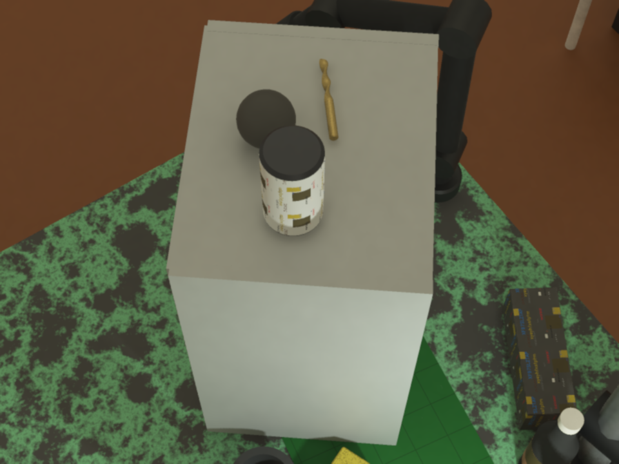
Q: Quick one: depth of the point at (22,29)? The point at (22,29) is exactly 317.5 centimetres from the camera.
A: The depth of the point at (22,29) is 317.5 centimetres.
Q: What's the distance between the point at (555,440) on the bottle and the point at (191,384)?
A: Going straight from the point at (555,440) on the bottle to the point at (191,384) covers 62.5 centimetres.
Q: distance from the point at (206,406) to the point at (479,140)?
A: The 3D distance between the point at (206,406) and the point at (479,140) comes to 154.6 centimetres.
